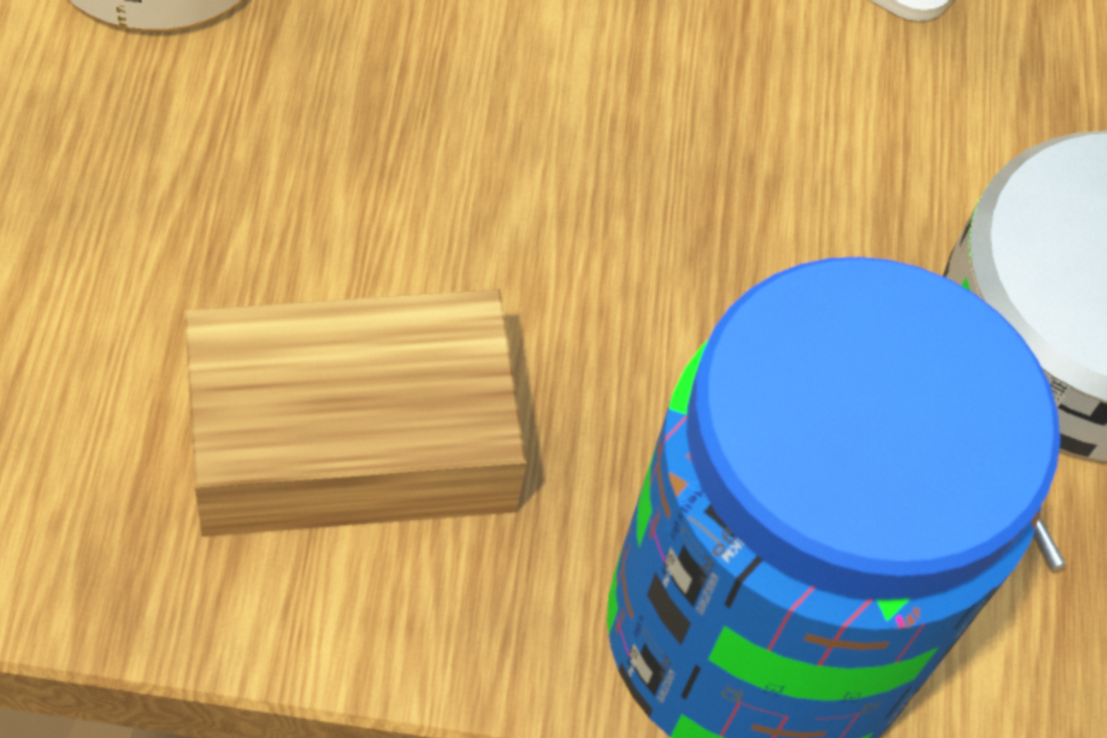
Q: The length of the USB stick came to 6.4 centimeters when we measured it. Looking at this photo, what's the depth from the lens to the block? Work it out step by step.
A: Actual size ~ 7.8 cm
Opposite edges: (191, 423), (517, 401)
Size in the image = sqrt((517 - 191)**2 + (423 - 401)**2) = 327 px
Focal length ~ 1860 px
Depth = focal length * actual size / size in the image = 1860 * 7.8 / 327 = 44.4 cm
